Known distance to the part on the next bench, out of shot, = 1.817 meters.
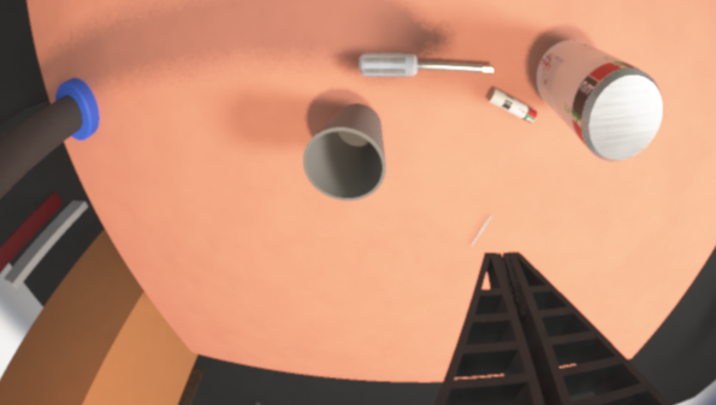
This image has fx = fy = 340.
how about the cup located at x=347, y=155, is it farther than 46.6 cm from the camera nope
